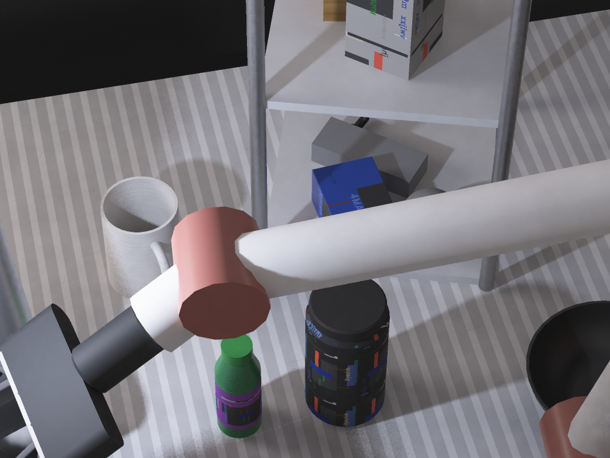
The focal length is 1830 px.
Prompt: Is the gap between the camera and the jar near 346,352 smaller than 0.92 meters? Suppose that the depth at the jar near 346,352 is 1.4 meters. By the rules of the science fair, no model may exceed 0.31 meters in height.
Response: Nope.

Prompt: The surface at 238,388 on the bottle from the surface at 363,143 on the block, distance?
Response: Roughly 0.32 meters.

